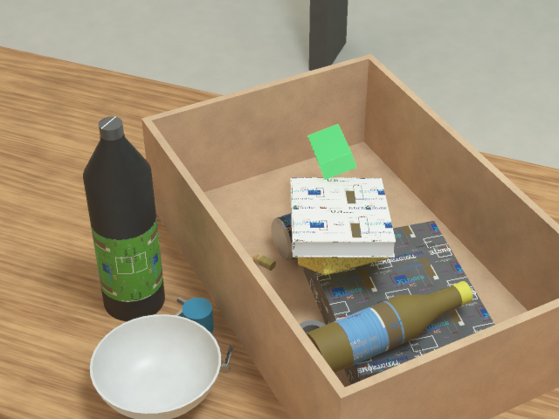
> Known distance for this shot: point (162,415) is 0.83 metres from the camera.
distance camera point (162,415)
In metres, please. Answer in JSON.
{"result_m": 0.83}
